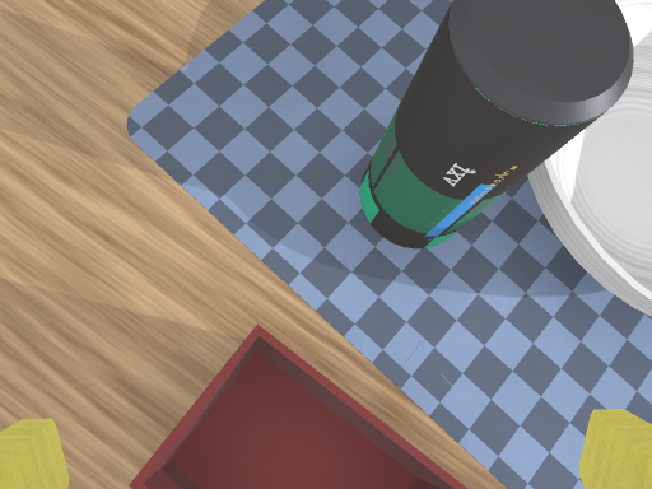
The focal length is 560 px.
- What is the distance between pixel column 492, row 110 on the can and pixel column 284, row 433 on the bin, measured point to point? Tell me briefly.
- Looks like 15.9 centimetres.
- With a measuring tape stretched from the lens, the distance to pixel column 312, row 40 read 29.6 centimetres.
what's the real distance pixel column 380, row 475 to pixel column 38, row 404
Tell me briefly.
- 14.7 centimetres
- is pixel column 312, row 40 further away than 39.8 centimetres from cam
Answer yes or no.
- no
